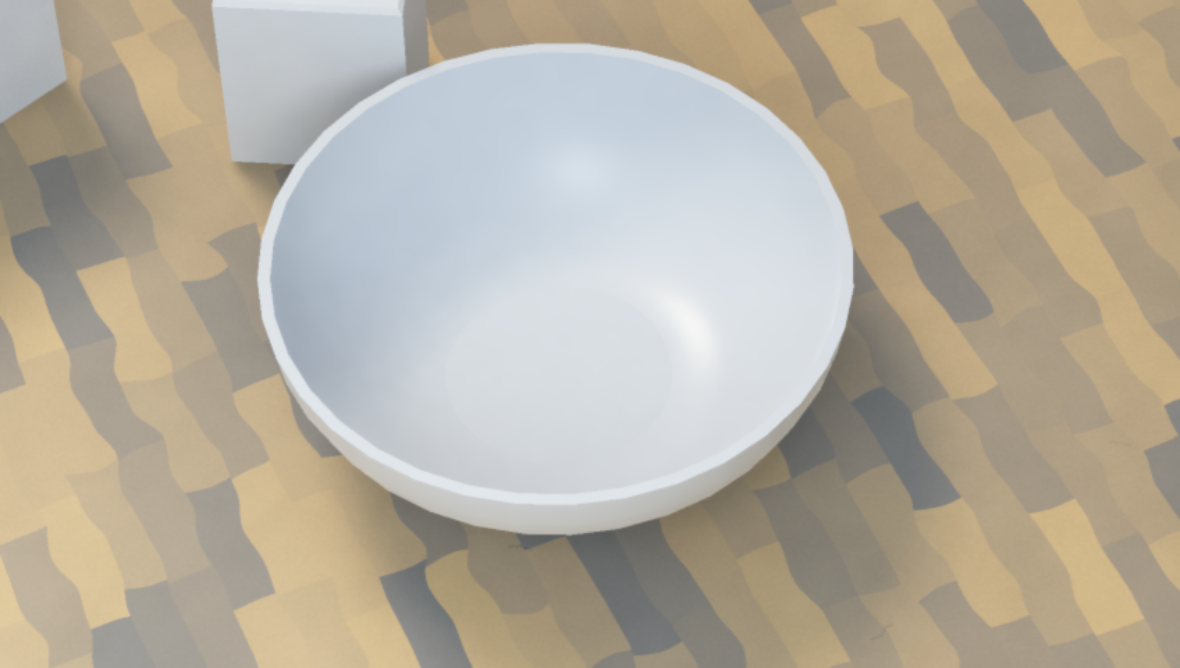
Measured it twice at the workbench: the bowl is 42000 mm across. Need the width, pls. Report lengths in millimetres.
It looks closer to 143 mm, so I'd double-check that 42000 mm.
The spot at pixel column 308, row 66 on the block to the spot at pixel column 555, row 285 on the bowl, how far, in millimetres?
85 mm
